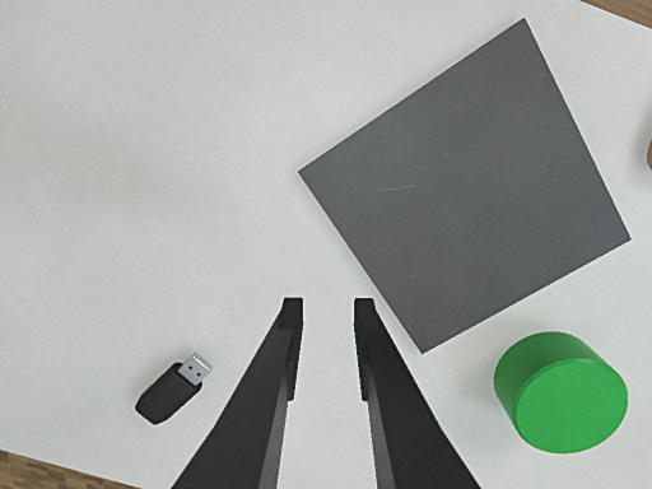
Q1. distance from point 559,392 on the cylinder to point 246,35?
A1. Roughly 0.201 meters

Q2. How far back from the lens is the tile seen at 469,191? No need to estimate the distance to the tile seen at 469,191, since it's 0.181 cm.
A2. I think there's been a mix-up: it looks like 0.181 meters, not 0.181 cm.

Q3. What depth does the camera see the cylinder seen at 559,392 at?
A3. Roughly 0.183 meters

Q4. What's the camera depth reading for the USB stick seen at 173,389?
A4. Roughly 0.206 meters

